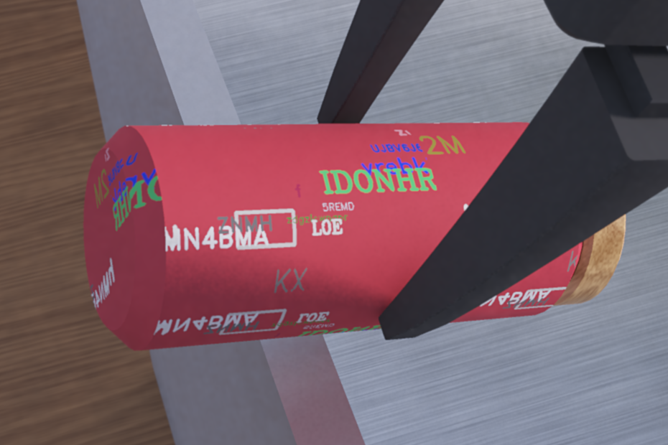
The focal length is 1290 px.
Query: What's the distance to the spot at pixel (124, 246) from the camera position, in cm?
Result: 33
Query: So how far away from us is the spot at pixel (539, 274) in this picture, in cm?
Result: 37.4
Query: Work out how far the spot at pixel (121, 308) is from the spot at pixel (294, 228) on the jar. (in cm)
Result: 5
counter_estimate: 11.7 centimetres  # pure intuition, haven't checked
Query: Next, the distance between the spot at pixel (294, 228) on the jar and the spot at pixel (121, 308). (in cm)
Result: 5
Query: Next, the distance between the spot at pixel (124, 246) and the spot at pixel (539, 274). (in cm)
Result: 12.2
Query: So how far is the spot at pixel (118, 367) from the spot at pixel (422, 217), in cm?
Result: 113.6
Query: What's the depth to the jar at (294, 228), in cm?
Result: 33.4
